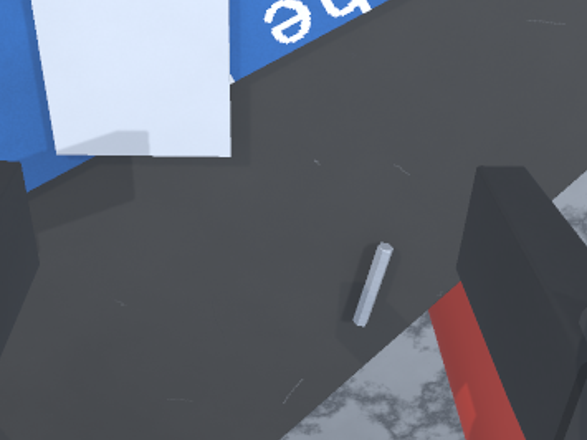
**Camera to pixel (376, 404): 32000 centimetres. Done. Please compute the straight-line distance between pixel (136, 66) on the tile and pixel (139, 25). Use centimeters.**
Close to 1.2 centimetres.

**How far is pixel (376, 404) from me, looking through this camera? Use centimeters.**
It looks closer to 119.6 centimetres, so I'd double-check that 32000 centimetres.

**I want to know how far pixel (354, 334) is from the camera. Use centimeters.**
Around 24.6 centimetres.

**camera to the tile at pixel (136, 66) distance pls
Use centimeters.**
Estimated at 17.6 centimetres.

